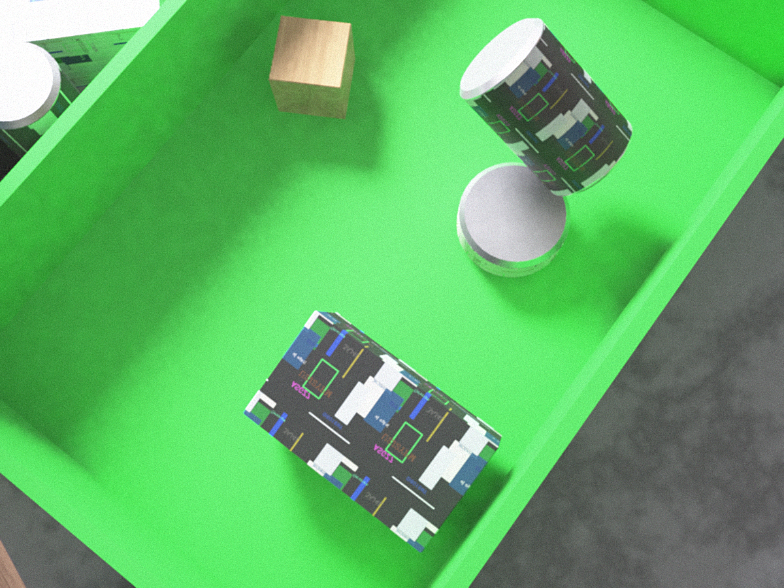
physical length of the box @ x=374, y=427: 153 millimetres
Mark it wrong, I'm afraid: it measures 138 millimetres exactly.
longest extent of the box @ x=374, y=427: 138 millimetres
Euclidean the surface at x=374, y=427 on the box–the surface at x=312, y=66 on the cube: 253 millimetres
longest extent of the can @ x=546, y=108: 112 millimetres
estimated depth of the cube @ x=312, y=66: 601 millimetres
